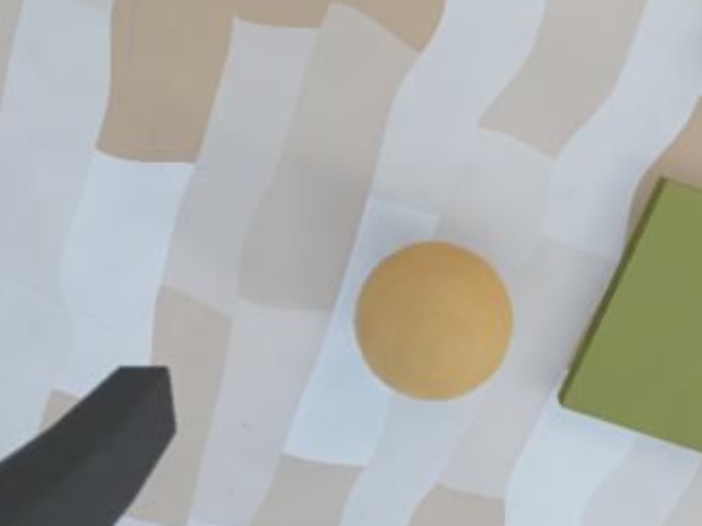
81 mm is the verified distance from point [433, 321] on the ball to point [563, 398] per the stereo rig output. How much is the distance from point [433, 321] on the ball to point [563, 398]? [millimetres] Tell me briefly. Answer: 81 mm
